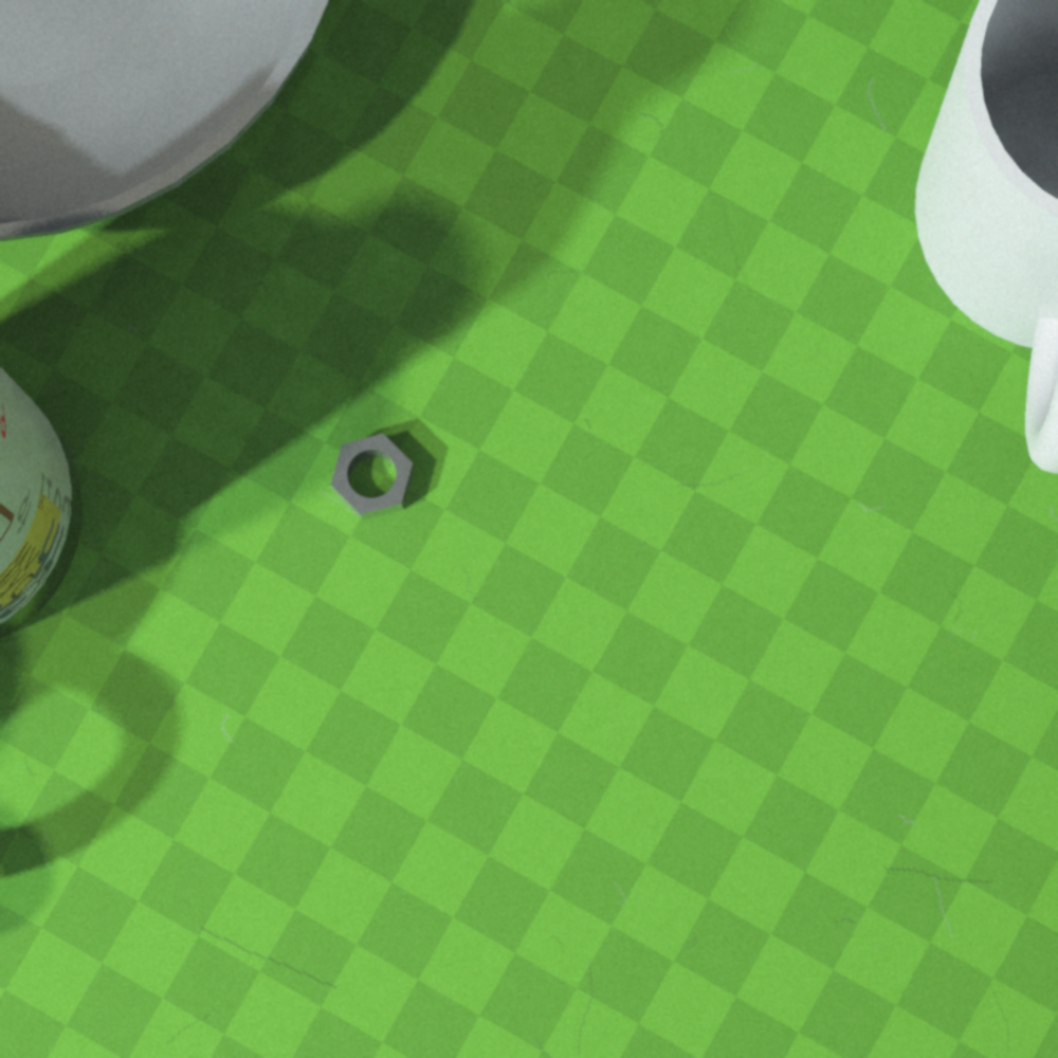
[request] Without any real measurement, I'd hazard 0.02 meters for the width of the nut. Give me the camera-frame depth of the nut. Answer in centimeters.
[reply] The nut has a depth from the camera of 69.2 cm.
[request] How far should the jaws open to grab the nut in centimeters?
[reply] The nut measures 1.9 cm across.
